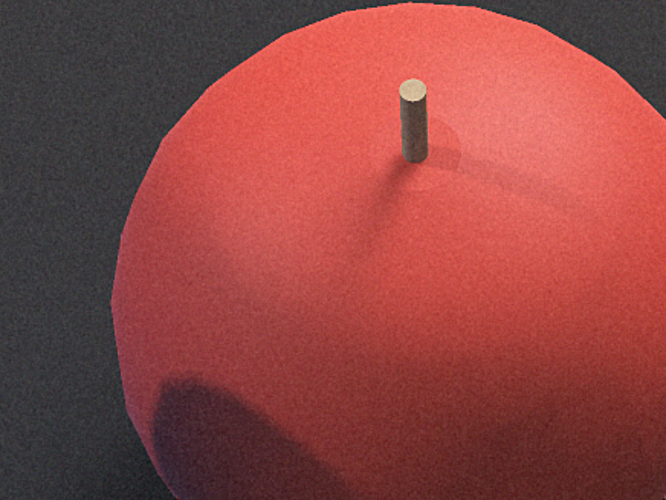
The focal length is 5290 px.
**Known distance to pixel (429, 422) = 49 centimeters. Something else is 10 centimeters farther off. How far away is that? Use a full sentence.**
Going by the figure you gave, it's 59 centimeters.

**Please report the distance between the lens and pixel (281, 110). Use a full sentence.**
Pixel (281, 110) sits 50.1 centimeters from the camera.

